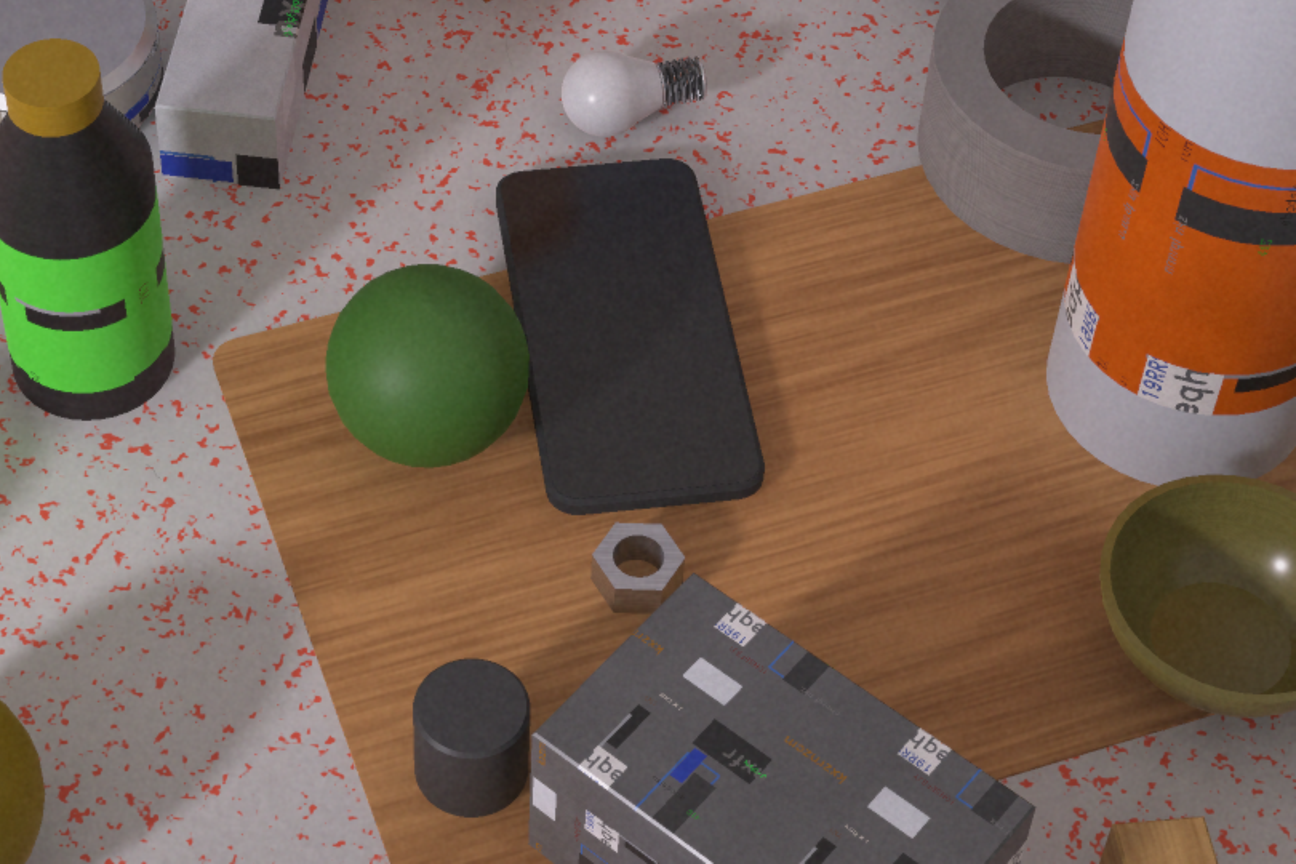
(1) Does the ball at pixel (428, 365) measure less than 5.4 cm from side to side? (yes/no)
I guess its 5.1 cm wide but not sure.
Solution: No
